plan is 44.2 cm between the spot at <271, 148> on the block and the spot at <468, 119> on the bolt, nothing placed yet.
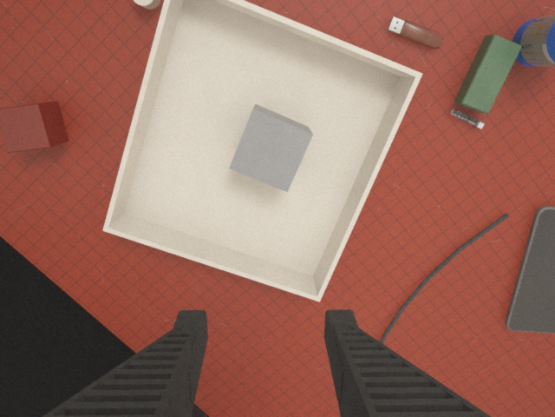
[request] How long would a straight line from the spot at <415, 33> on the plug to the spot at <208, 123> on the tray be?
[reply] Roughly 21.8 cm.
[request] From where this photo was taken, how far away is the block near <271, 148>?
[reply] Roughly 38.3 cm.
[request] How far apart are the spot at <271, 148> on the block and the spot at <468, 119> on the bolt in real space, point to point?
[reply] Roughly 20.7 cm.
